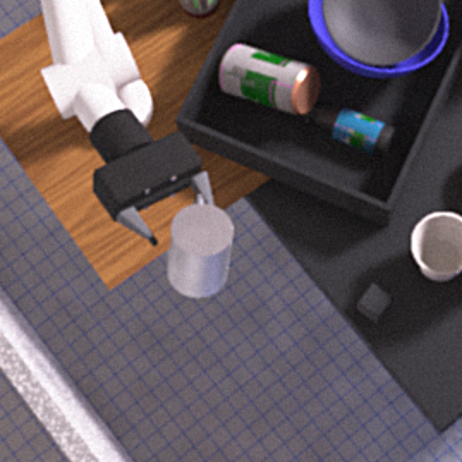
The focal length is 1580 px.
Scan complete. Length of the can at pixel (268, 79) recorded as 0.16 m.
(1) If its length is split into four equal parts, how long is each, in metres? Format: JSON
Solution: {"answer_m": 0.04}
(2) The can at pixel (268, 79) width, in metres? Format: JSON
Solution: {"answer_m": 0.07}
